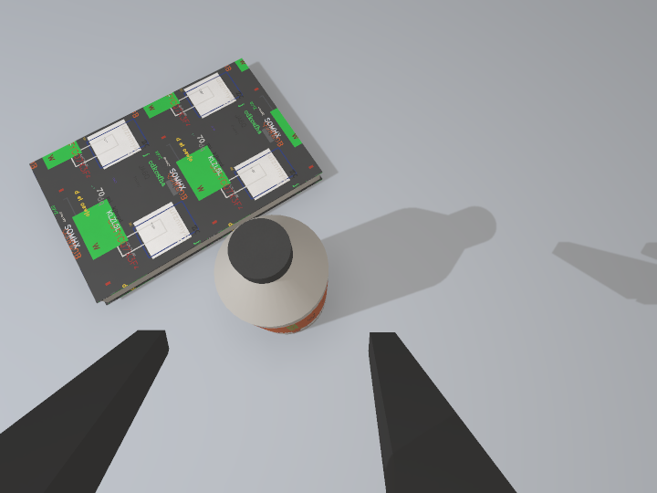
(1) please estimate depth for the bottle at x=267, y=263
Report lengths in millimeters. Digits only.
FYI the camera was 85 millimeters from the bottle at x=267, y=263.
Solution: 85
